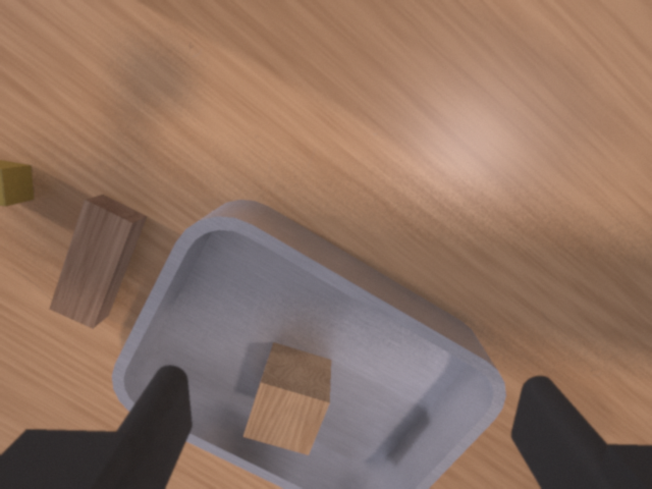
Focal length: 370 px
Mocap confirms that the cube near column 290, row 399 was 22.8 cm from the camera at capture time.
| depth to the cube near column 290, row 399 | 22.8 cm |
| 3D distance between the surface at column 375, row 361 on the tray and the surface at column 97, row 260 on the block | 19.9 cm |
